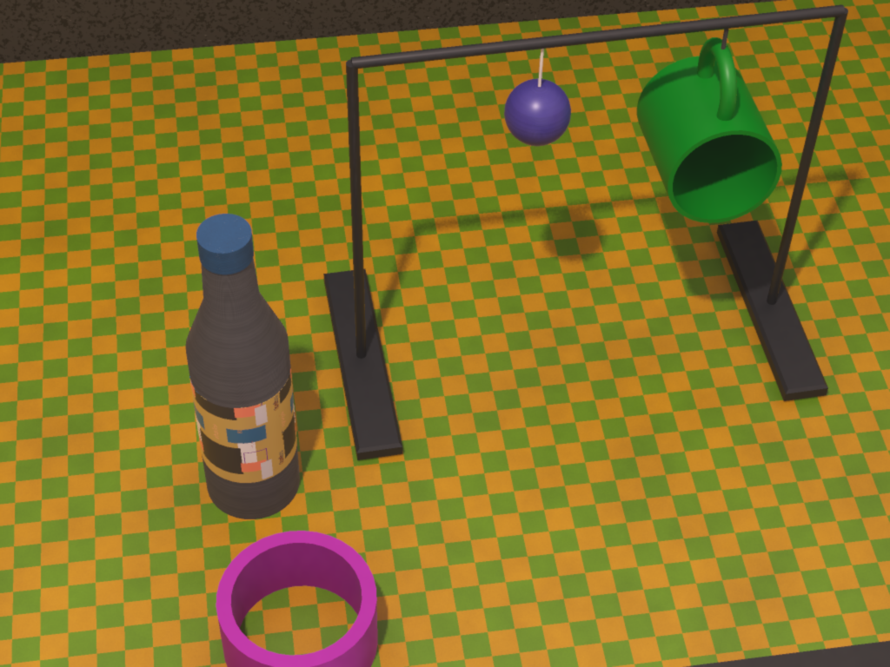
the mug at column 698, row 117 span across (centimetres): 6.9
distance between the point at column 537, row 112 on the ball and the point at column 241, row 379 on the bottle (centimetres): 23.2
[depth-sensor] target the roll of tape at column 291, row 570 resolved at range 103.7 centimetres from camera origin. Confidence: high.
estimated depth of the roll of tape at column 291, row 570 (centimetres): 103.7
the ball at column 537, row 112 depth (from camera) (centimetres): 99.6
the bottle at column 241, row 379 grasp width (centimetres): 5.9
